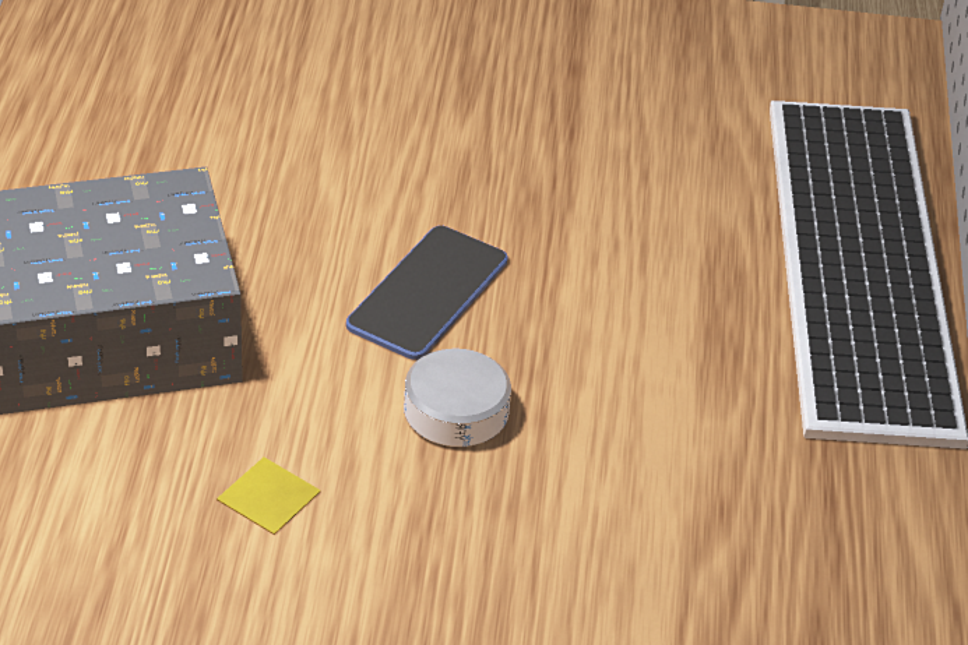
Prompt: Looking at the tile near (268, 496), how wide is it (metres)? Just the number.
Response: 0.06

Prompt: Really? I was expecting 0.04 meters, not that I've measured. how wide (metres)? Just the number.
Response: 0.06

